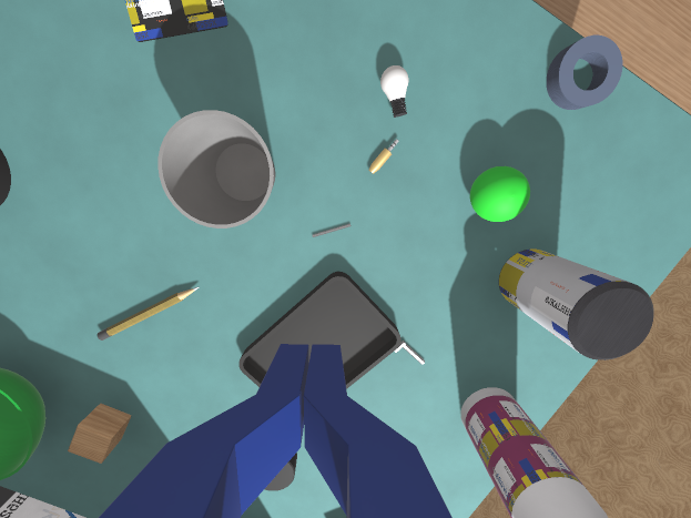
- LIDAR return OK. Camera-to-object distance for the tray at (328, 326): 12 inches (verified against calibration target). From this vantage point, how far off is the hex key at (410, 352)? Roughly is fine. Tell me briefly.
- Depth: 12 inches.
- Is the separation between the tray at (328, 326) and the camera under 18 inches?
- Yes.
